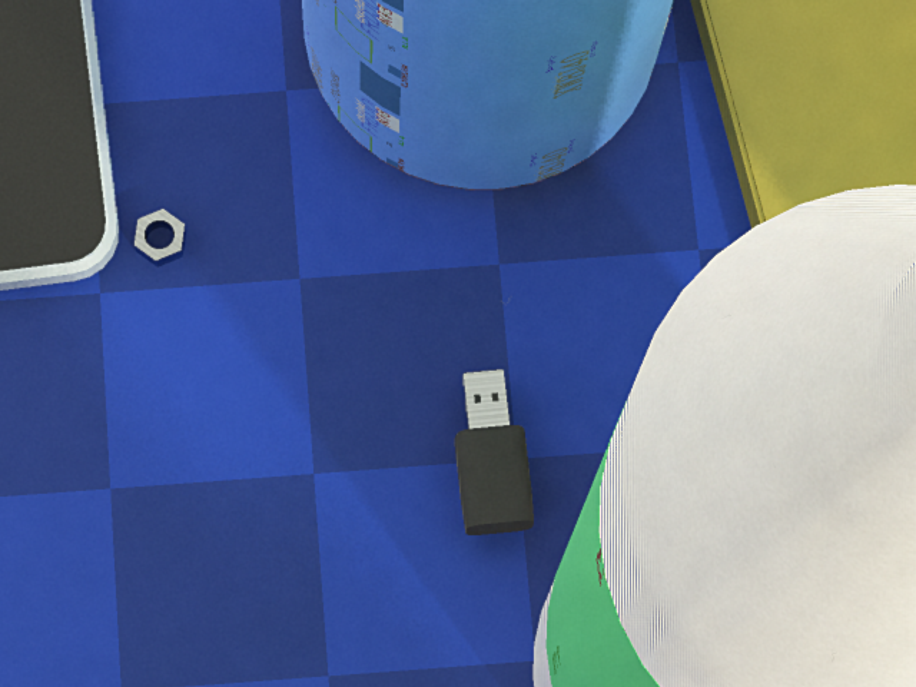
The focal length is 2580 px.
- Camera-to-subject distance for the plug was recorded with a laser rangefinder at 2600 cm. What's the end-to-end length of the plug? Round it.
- 3 cm
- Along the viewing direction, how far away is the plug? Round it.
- It looks closer to 51 cm, so I'd double-check that 2600 cm.
